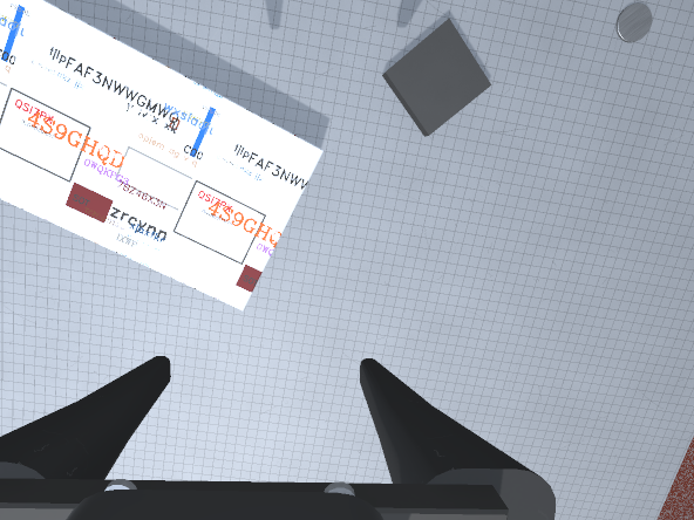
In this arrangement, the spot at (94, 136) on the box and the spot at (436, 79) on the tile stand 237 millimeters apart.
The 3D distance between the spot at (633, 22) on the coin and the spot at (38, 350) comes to 516 millimeters.
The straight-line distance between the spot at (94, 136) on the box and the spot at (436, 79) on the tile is 237 millimeters.
